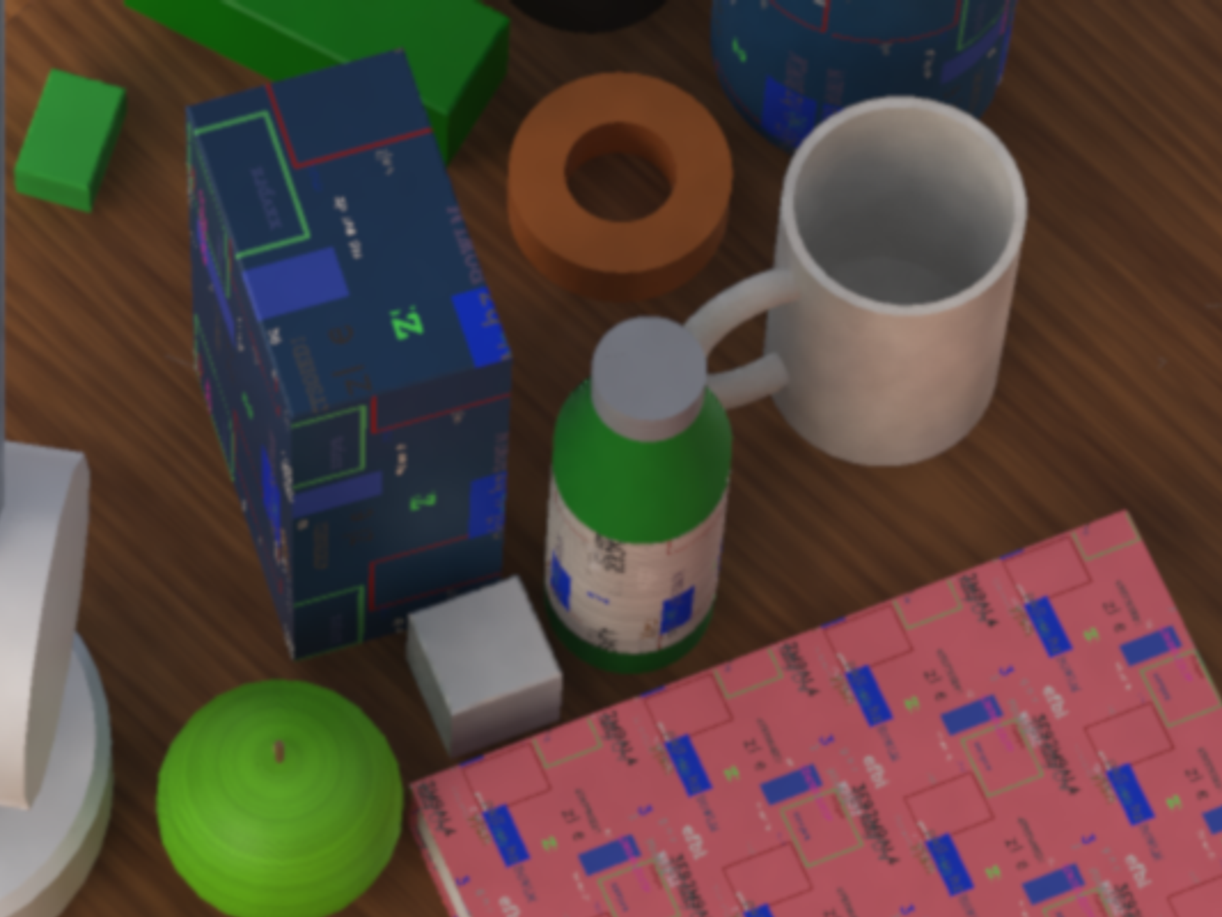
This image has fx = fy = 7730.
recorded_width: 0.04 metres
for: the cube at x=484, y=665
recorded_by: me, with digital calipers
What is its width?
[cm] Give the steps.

Physical span = 4.0 cm (as stated)
No estimate is needed, so the answer is 4.0 cm.
